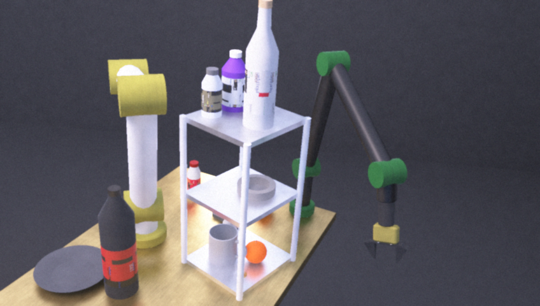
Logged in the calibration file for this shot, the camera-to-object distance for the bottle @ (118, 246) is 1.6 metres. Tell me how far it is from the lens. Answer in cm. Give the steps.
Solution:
Depth ≈ 160.0 cm (given)
No estimate is needed, so the answer is 160.0 cm.
